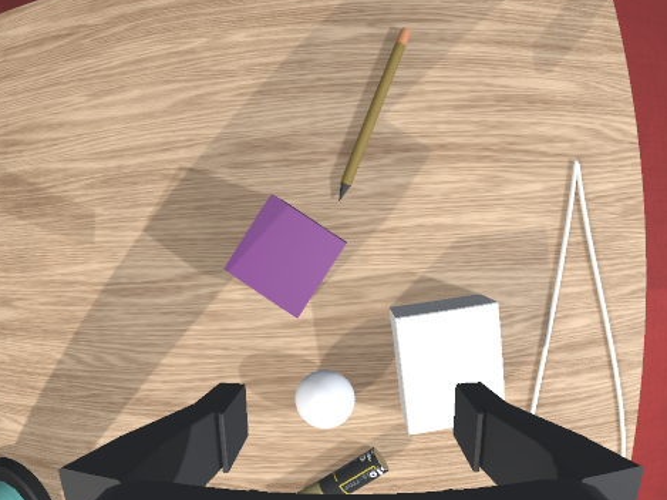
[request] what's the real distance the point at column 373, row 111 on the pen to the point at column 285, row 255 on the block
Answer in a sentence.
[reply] That's roughly 11.8 centimeters.
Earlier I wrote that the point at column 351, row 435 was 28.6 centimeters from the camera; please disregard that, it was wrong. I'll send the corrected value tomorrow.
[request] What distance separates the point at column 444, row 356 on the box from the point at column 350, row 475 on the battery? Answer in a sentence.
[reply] The distance is about 11.3 centimeters.
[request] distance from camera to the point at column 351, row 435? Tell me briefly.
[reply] Maybe 31.3 centimeters.
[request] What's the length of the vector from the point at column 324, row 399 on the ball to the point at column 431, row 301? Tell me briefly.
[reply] Roughly 9.9 centimeters.
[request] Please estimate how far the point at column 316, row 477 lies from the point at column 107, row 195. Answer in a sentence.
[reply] The distance is about 26.4 centimeters.
